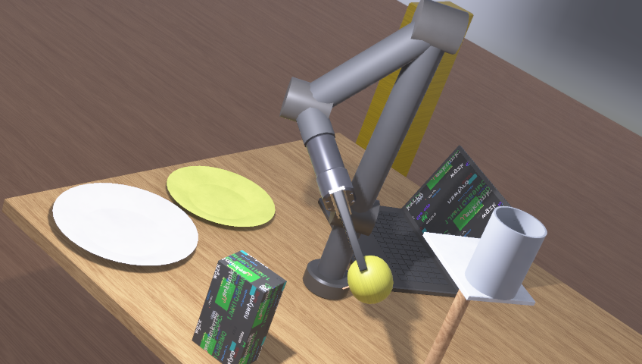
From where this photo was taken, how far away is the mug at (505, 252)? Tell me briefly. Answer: Depth: 131cm.
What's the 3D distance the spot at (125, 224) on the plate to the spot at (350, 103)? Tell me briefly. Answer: Estimated: 296cm.
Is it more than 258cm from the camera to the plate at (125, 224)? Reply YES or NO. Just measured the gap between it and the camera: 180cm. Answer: NO
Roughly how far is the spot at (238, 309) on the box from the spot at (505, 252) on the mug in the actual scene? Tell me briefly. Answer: Straight line: 43cm.
